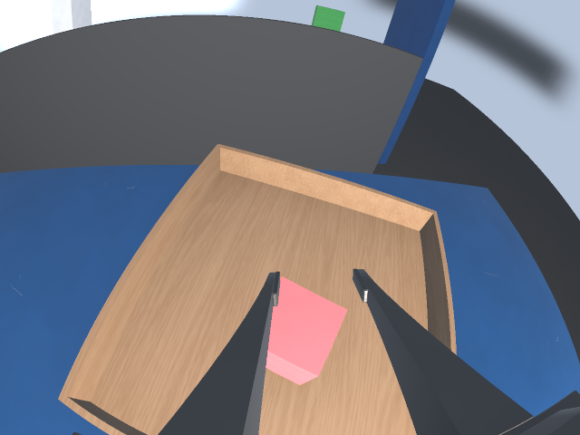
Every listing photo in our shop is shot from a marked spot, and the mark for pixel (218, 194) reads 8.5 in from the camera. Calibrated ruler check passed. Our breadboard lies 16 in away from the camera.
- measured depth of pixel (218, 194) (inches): 8.5
